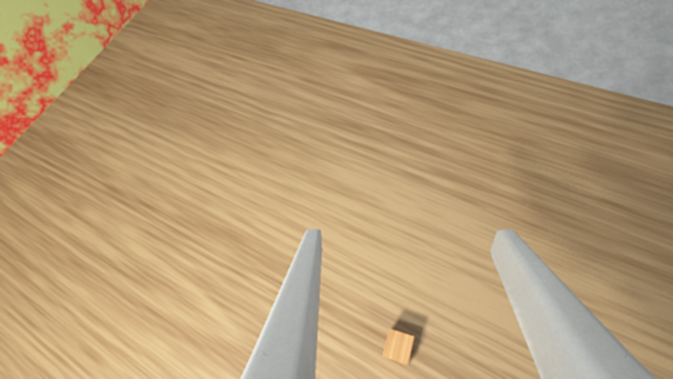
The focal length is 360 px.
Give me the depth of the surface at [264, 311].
38.2cm
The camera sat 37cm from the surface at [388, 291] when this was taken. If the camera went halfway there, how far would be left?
18.5cm
